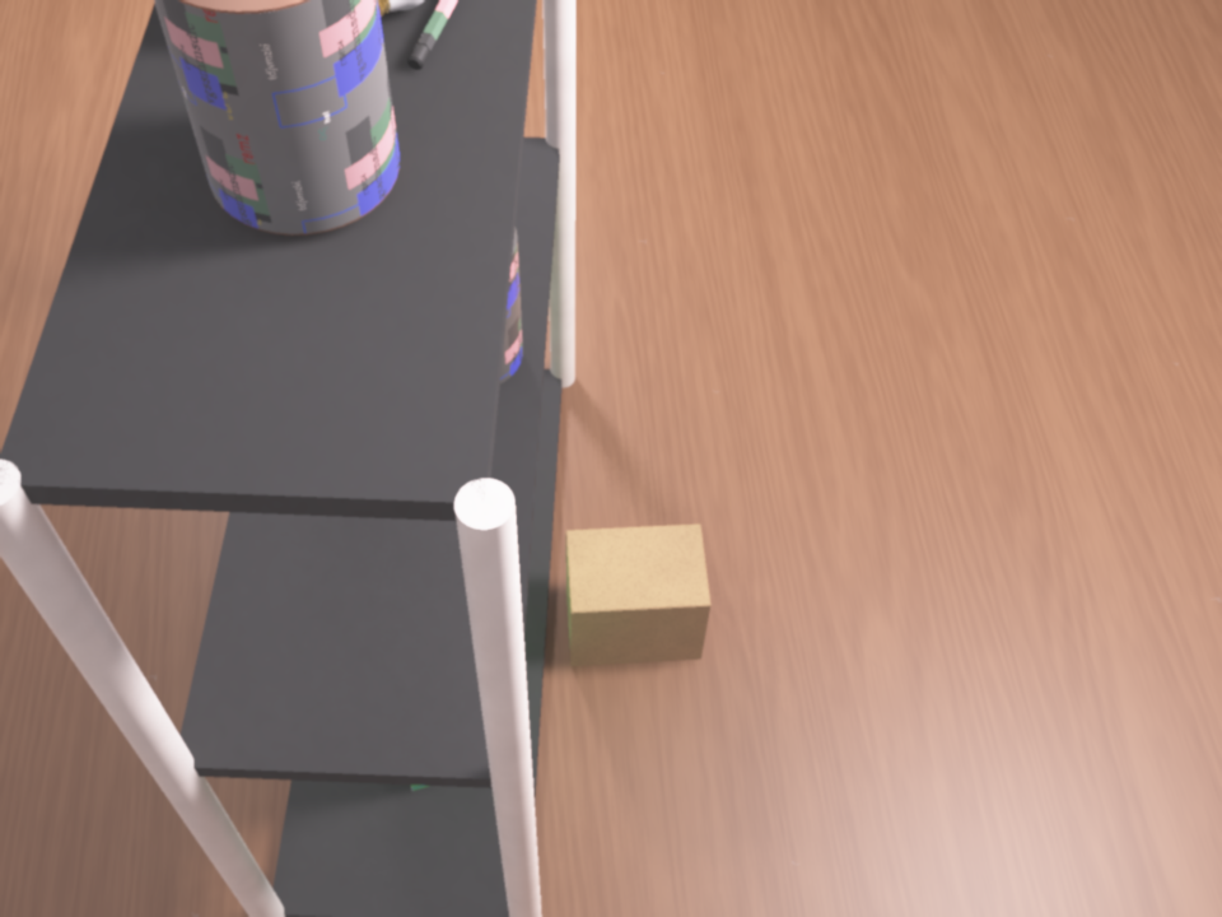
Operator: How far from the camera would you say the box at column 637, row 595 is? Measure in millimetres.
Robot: The range from the camera to the box at column 637, row 595 is 929 millimeters.
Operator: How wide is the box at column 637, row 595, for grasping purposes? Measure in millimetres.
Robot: The box at column 637, row 595 measures 96 millimeters across.
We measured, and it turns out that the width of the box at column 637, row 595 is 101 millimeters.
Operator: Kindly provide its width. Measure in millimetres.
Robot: For the box at column 637, row 595, the width is 101 millimeters.
